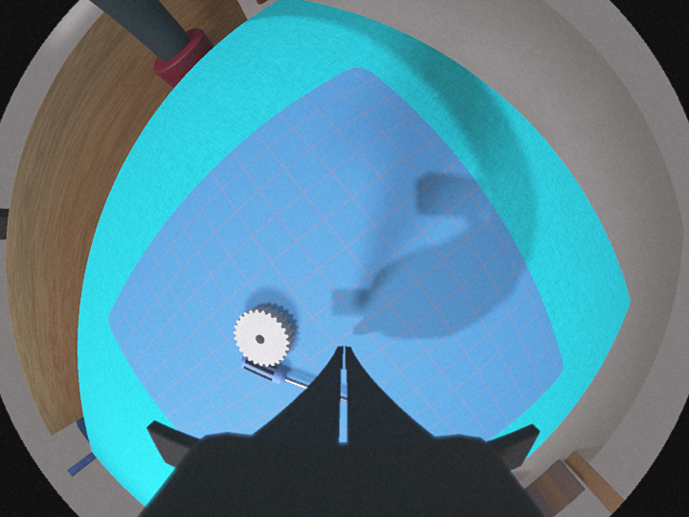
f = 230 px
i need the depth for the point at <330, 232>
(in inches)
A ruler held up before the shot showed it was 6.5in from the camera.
6.5in
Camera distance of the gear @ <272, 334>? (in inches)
6.1in
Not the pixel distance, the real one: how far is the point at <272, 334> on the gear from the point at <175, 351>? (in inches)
5.1in
